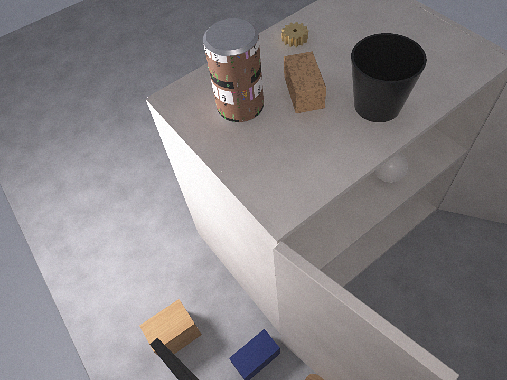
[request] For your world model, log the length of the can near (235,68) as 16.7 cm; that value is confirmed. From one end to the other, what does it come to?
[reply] The overall length of the can near (235,68) works out to 16.7 cm.
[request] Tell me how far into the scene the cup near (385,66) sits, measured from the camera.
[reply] In camera coordinates, the cup near (385,66) has a depth of 74.6 cm.
